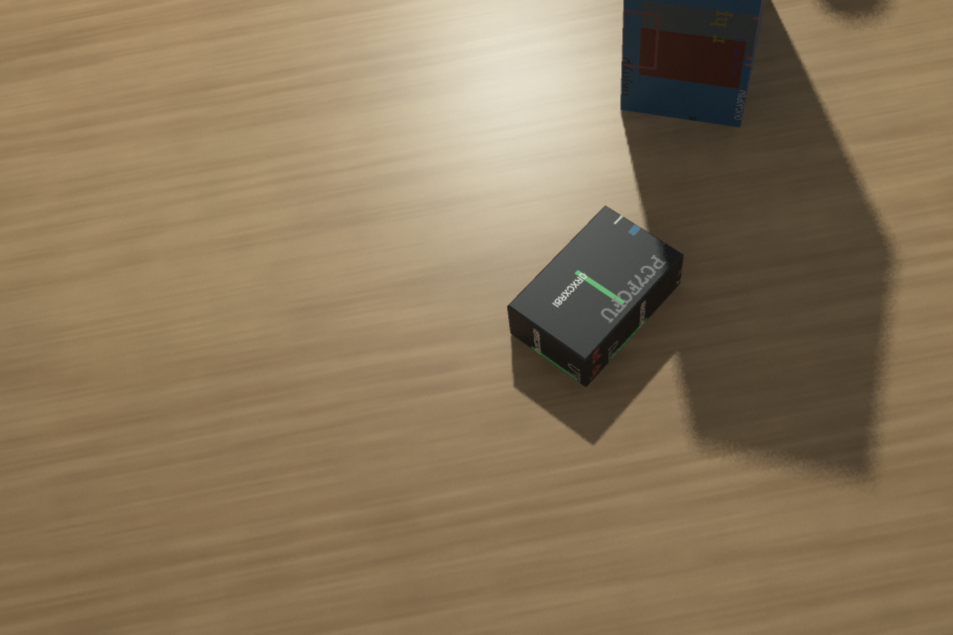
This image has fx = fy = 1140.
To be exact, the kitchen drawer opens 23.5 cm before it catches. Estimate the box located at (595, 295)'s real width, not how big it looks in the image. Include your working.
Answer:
Depth ≈ 52.7 cm
Endpoints: (555, 256), (637, 330)
Size in the image = sqrt((637 - 555)^2 + (330 - 256)^2) = 110 px
Physical size = depth * size in the image / focal length = 52.7 * 110 / 1140 = 5.1 cm
